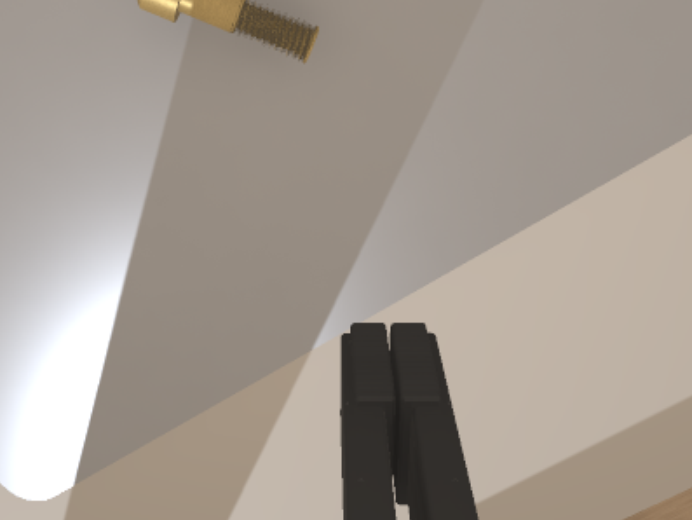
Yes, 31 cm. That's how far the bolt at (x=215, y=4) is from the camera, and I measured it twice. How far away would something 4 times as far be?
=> 124 cm.
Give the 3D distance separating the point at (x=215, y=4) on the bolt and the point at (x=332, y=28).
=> Roughly 5.5 cm.
